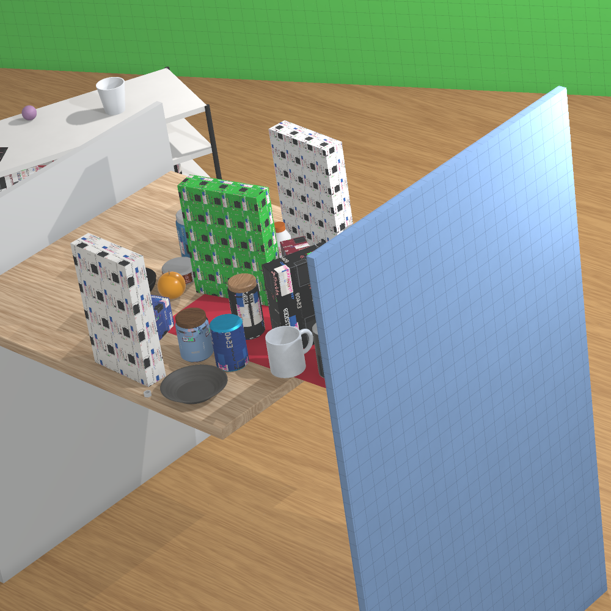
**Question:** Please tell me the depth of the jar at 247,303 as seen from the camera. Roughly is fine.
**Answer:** The jar at 247,303 sits about 538 cm away.

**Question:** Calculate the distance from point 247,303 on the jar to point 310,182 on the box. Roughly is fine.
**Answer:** Around 41 cm, point to point.

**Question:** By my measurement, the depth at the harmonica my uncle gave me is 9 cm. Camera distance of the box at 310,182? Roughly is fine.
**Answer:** Roughly 564 cm from the viewpoint.

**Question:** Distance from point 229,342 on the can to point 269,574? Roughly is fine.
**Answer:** My estimate is 95 cm.

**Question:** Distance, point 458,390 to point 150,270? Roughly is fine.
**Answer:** Around 94 cm.

